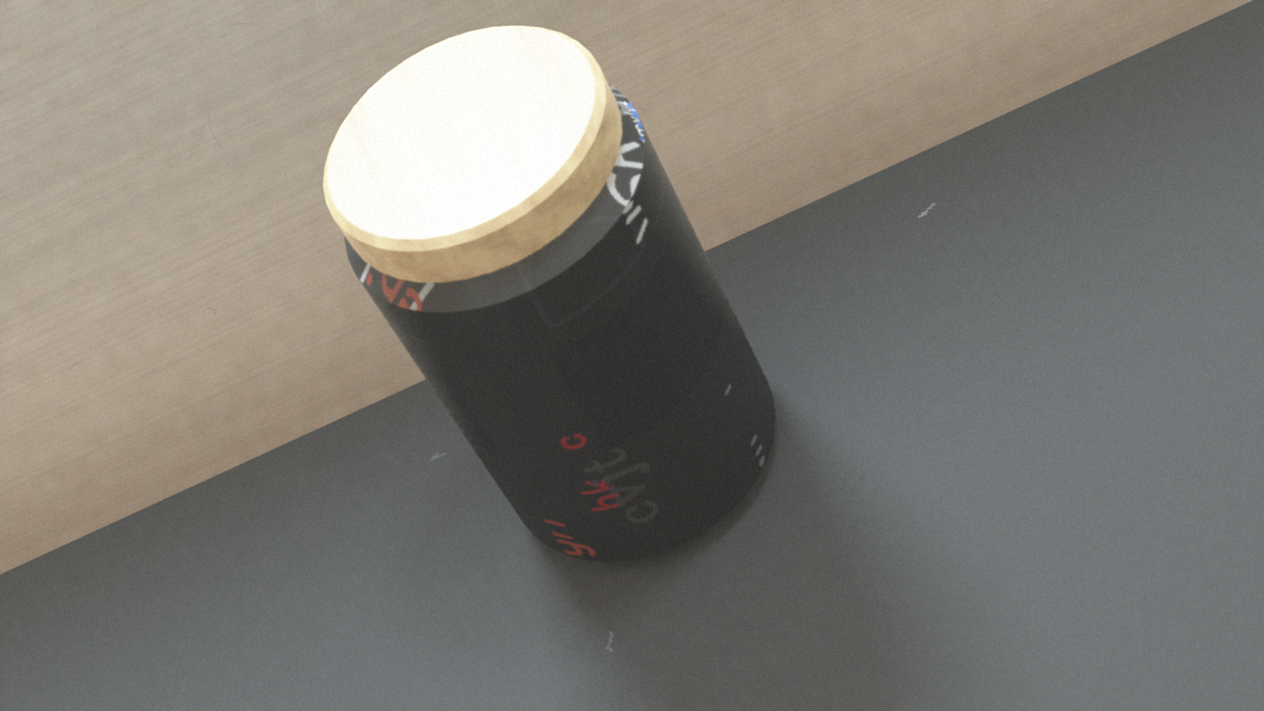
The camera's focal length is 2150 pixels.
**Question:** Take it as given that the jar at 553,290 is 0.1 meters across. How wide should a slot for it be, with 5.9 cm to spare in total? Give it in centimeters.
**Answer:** 15.9 cm.

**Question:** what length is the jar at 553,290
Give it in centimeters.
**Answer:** 19.2 cm.

